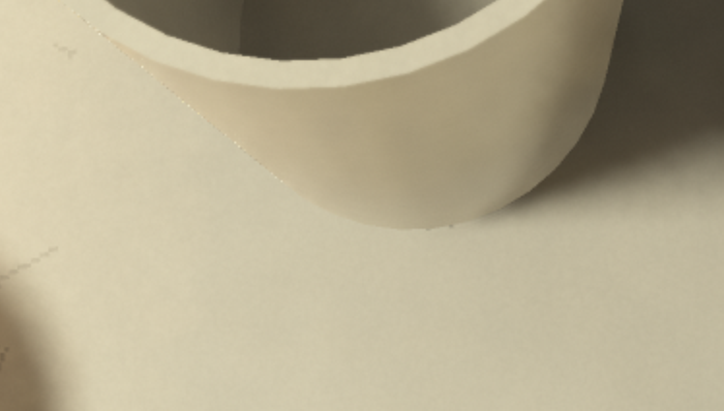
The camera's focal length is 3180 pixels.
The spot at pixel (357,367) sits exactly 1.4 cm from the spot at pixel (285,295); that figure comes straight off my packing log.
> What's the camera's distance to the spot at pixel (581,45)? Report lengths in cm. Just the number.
36.5
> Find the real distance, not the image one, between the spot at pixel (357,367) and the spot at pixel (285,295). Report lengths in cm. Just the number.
1.4
